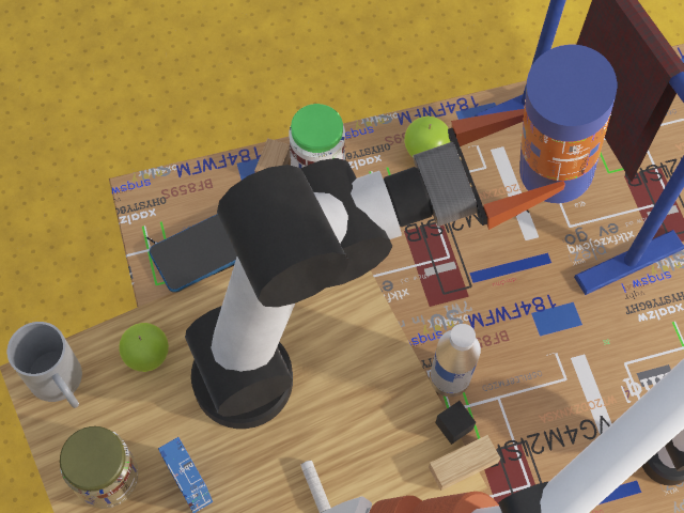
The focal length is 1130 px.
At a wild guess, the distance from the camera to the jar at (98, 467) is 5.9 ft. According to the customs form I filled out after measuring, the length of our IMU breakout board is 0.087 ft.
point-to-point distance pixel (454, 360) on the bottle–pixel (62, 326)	4.1 ft
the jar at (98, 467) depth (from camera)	4.4 ft
